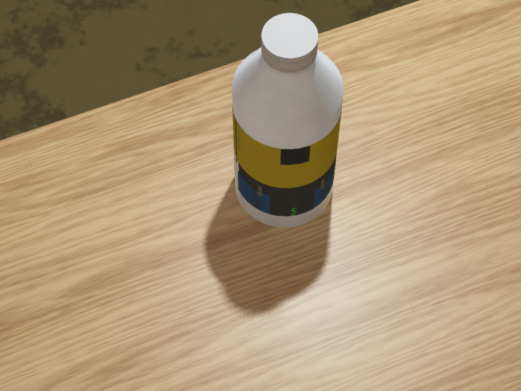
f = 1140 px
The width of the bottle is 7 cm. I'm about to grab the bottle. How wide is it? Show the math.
Real size ≈ 7.0 cm, as given
So the width is 7.0 cm.
